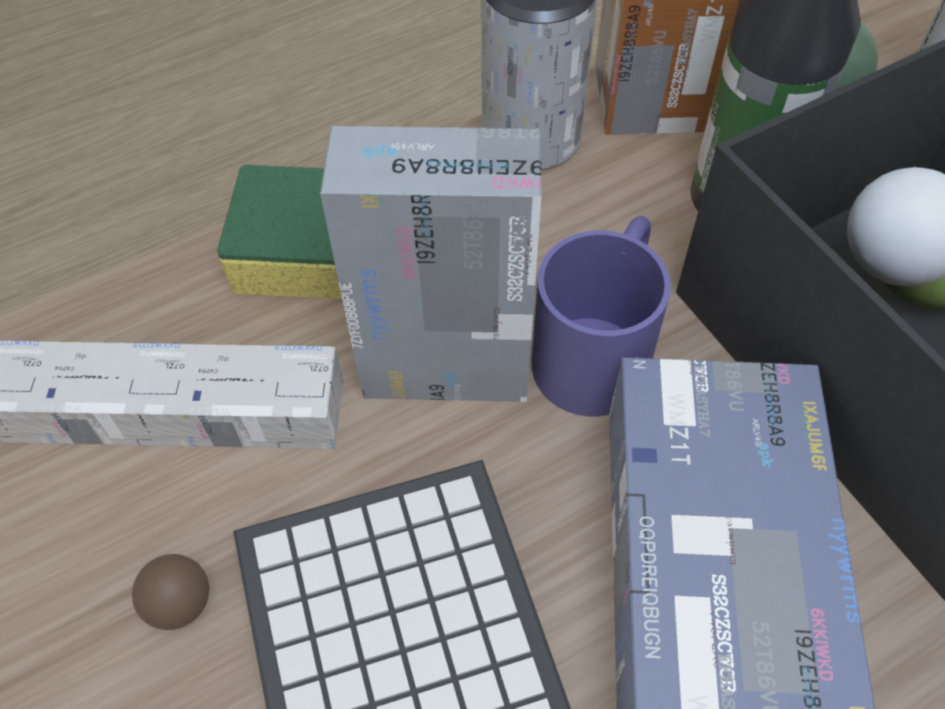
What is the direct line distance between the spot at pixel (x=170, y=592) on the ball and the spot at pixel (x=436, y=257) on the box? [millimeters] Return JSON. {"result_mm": 195}
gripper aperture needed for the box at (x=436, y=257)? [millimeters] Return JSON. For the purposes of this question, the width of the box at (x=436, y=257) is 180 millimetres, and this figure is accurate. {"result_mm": 180}
